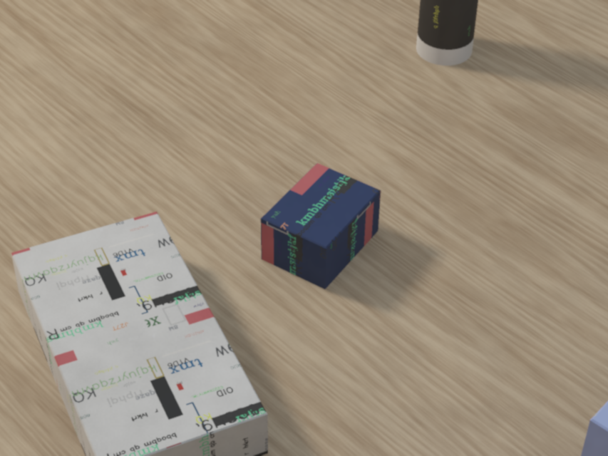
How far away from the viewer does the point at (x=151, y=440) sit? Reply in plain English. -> Along the camera's viewing axis, the point at (x=151, y=440) is 0.699 m out.
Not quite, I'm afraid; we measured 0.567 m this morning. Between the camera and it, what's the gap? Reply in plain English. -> The depth of the point at (x=151, y=440) is 0.567 m.
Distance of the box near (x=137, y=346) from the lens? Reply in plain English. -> Seen from the camera, the box near (x=137, y=346) lies at a depth of 0.607 m.
